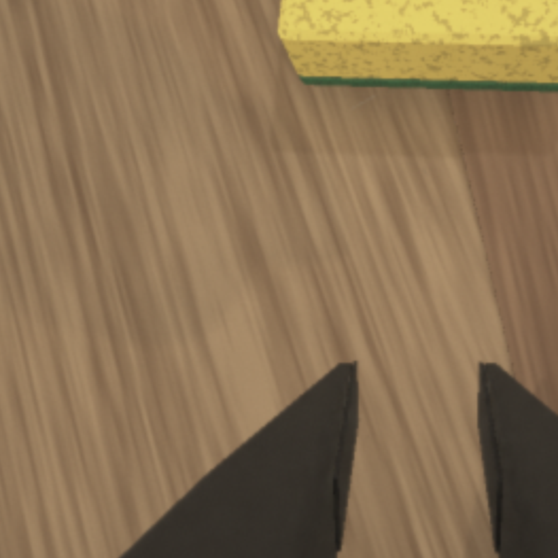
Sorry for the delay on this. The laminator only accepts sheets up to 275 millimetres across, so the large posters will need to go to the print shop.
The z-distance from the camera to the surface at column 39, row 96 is 249 millimetres.
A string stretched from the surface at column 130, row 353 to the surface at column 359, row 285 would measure 72 millimetres.
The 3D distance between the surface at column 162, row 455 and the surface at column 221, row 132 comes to 99 millimetres.
